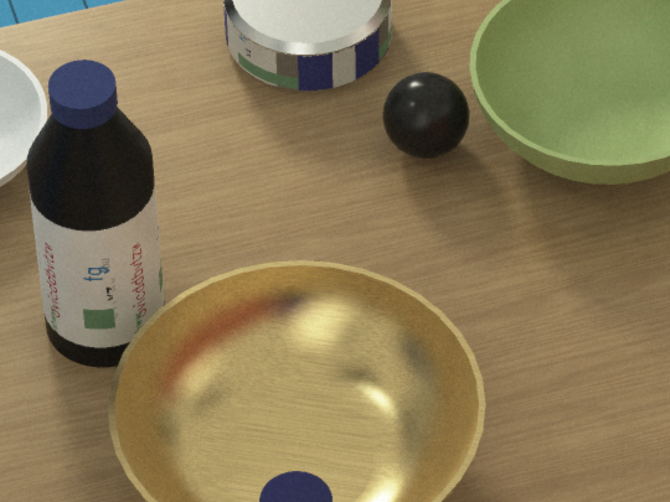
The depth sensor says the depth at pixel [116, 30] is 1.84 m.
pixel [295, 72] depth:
1.79 m
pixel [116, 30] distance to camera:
1.84 m
